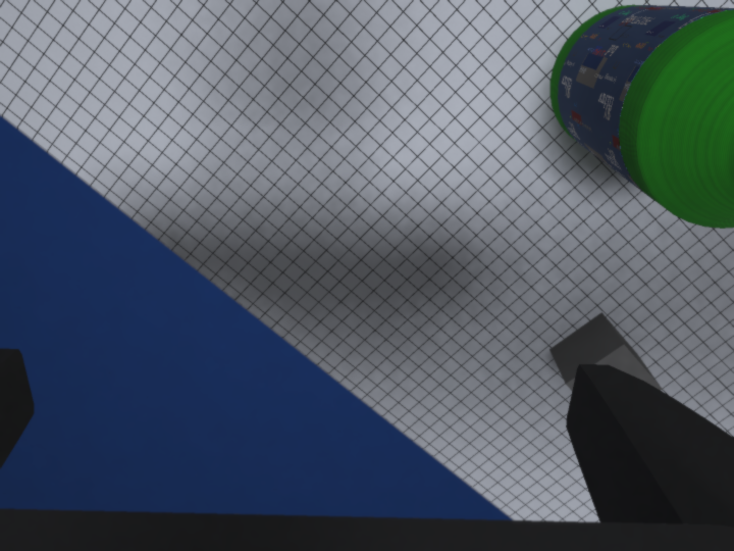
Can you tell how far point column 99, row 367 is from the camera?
Around 127.6 cm
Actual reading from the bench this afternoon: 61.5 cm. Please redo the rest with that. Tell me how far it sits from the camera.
61.5 cm
